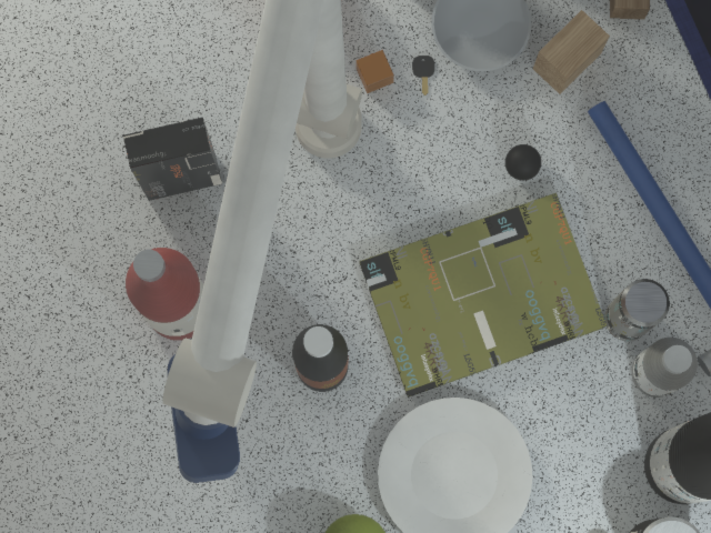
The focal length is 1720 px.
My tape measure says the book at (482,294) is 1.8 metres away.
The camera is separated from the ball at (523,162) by 1.8 metres.
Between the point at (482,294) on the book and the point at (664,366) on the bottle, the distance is 0.22 metres.
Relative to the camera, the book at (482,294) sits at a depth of 1.8 metres.
